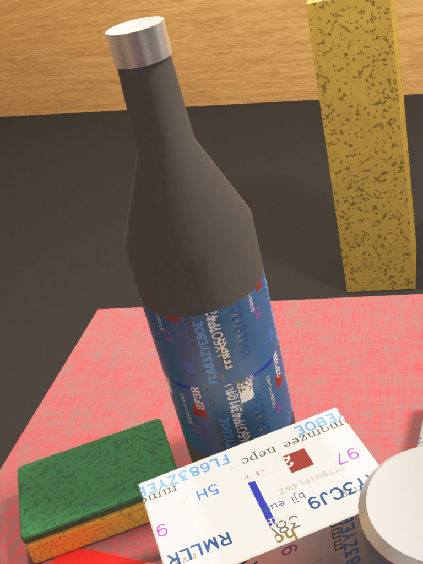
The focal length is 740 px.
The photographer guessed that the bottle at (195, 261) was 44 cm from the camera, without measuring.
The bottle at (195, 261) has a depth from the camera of 39.7 cm.
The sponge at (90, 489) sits 49.3 cm from the camera.
